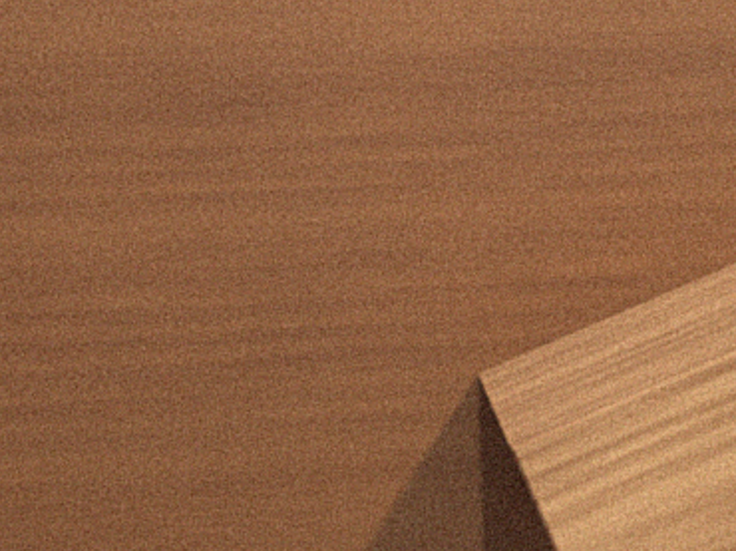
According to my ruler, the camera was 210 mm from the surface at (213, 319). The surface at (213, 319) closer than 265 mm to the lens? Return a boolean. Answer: True
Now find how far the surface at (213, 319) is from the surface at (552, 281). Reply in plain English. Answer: In the real scene, the surface at (552, 281) and the surface at (213, 319) are separated by 76 mm, point to point.
